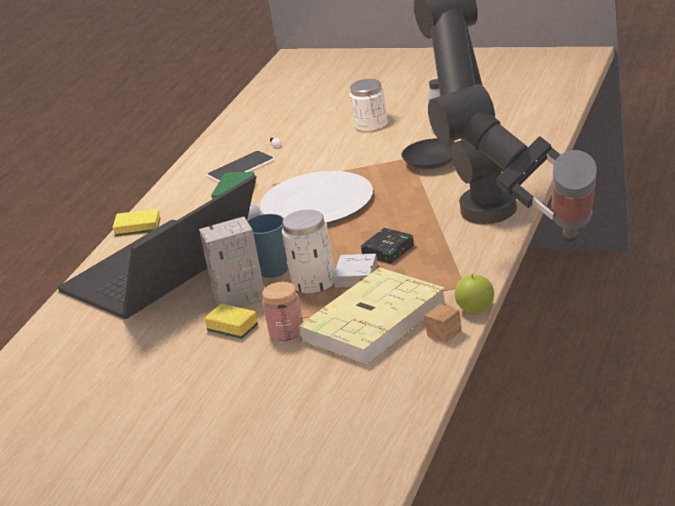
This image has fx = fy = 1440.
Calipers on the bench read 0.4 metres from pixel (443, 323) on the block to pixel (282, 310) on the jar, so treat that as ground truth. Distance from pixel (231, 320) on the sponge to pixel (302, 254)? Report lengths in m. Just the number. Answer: 0.25
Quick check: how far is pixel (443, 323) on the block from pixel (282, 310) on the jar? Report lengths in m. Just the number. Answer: 0.4
